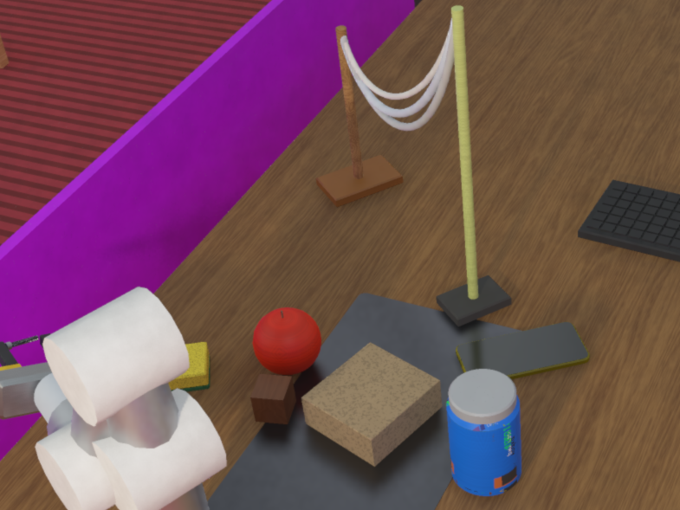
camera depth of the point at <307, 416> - 1.4 metres
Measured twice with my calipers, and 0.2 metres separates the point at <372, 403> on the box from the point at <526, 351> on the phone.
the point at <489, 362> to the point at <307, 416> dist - 0.2 metres
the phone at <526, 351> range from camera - 1.4 metres
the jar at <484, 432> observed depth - 1.1 metres
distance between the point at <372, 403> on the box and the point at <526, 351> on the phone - 0.2 metres
